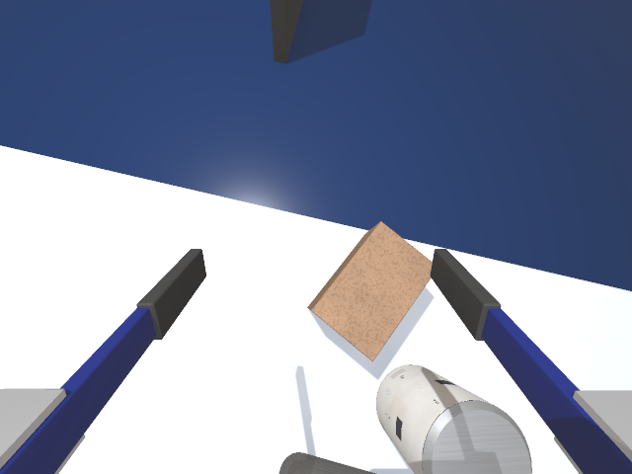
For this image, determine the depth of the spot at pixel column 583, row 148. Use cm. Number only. 135.1
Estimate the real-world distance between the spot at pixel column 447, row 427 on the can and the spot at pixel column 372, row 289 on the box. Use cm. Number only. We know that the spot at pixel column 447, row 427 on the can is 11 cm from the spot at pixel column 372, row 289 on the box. 11
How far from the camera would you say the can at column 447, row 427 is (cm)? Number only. 19.3
